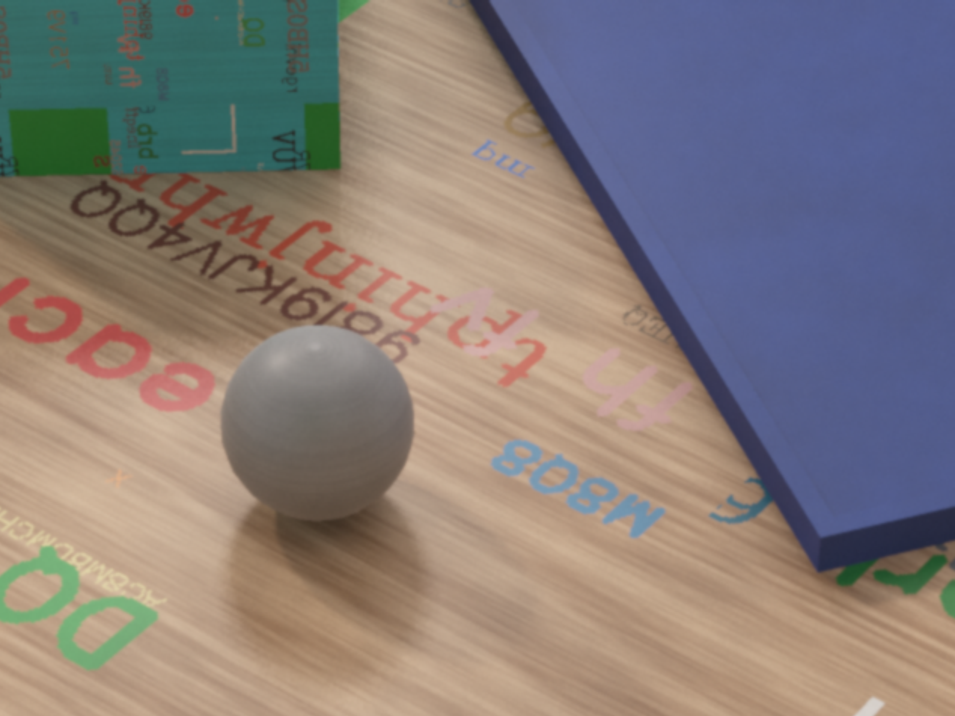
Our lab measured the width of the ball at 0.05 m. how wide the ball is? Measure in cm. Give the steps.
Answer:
Physical size = 5.0 cm (as stated)
Answer: 5.0 cm
